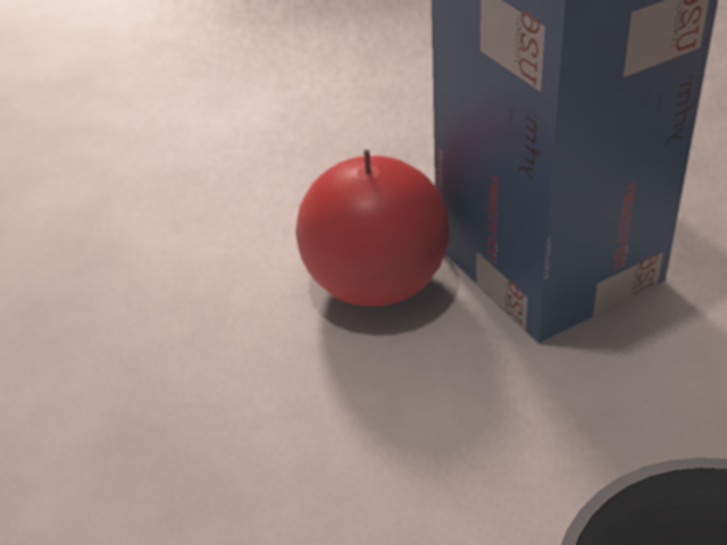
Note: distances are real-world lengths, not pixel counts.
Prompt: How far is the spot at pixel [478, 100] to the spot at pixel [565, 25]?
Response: 64 millimeters

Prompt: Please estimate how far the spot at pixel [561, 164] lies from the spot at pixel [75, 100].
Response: 326 millimeters

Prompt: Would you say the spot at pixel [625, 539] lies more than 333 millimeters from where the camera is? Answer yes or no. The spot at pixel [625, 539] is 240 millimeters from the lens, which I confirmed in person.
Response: no

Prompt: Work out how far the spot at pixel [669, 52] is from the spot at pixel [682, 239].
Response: 120 millimeters

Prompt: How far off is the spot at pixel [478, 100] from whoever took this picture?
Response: 345 millimeters

